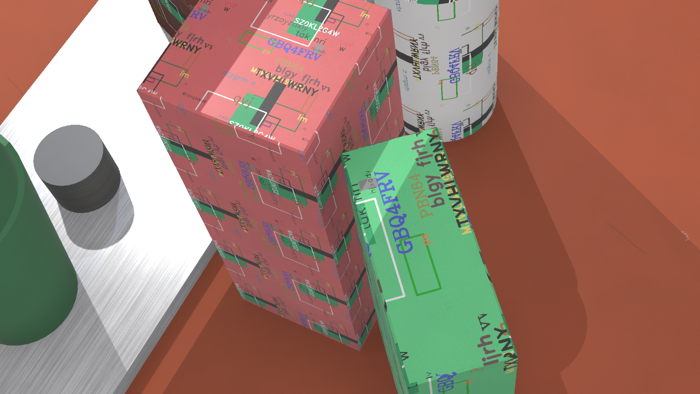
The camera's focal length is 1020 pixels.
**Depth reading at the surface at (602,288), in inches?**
approx. 20.9 inches

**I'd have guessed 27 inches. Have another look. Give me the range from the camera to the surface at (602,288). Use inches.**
approx. 20.9 inches

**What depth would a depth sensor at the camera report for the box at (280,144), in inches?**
approx. 14.2 inches

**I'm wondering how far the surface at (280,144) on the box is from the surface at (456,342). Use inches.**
approx. 3.6 inches

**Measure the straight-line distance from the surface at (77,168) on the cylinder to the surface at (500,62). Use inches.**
approx. 10 inches

